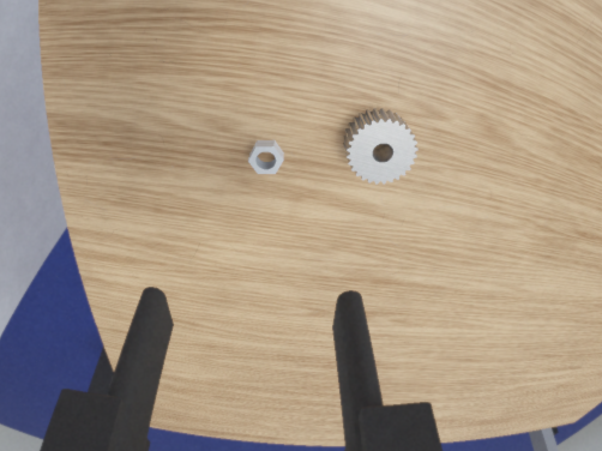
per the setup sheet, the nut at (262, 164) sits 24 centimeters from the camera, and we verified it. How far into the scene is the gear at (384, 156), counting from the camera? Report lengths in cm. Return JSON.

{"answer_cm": 22.9}

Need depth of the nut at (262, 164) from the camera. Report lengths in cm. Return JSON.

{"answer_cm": 24}

